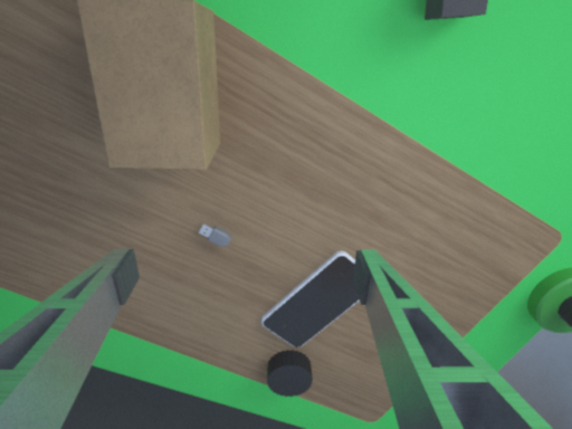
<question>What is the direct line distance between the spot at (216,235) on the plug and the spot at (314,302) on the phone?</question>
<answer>Estimated: 14.7 cm.</answer>
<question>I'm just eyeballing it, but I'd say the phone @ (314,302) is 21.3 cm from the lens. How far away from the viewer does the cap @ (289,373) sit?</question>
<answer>About 46.3 cm from the camera.</answer>
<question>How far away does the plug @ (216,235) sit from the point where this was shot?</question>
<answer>38.8 cm or so.</answer>
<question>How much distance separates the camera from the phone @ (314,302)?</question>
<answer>Estimated at 43.5 cm.</answer>
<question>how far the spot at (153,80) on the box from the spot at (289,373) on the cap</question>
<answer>Approximately 38.2 cm.</answer>
